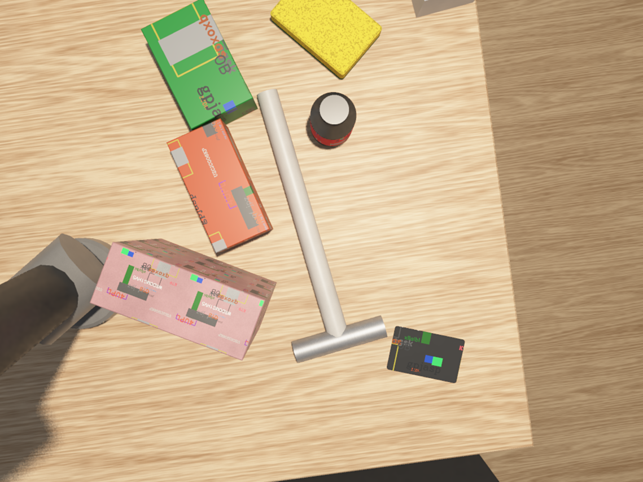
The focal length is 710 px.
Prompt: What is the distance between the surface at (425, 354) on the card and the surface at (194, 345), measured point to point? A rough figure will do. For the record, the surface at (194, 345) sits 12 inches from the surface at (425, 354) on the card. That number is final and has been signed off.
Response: 12 inches

